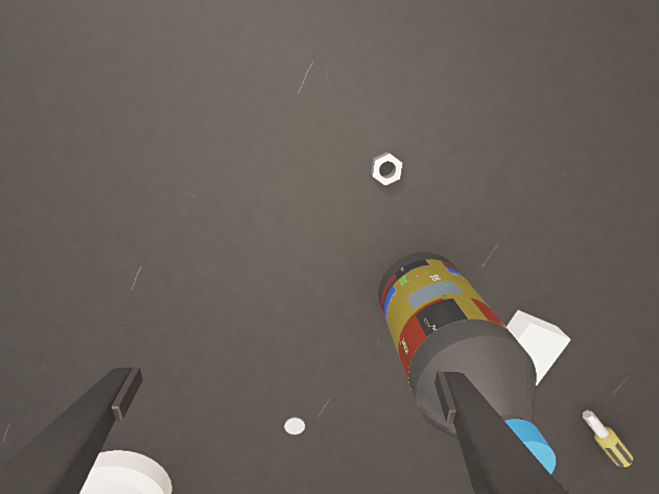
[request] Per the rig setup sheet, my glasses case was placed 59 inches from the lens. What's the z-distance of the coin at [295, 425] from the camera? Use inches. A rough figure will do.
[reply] 15 inches.
